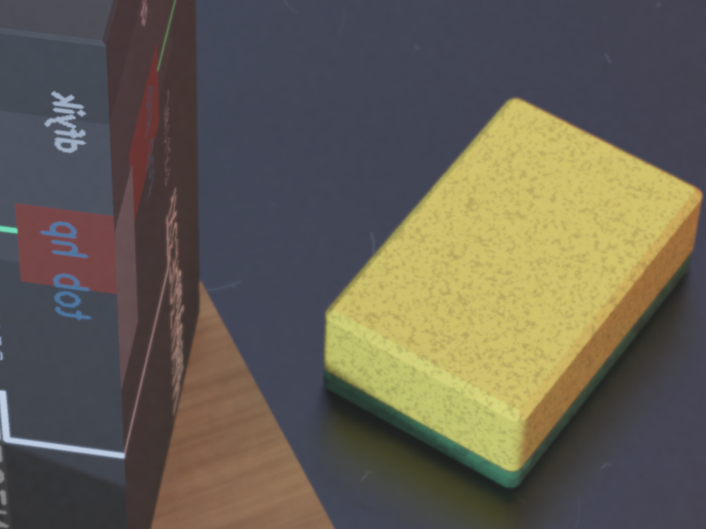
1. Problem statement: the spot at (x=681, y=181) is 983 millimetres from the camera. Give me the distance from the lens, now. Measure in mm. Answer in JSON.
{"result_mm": 983}
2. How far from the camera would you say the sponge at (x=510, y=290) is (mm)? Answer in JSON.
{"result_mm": 953}
